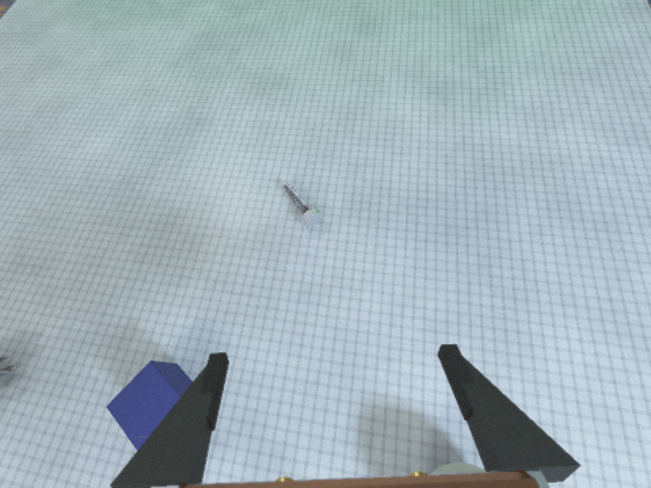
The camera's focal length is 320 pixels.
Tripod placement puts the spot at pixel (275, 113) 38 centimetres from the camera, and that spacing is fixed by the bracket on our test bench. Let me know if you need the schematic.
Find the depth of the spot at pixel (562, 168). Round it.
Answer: about 32 centimetres
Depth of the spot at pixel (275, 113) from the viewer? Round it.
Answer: 38 centimetres
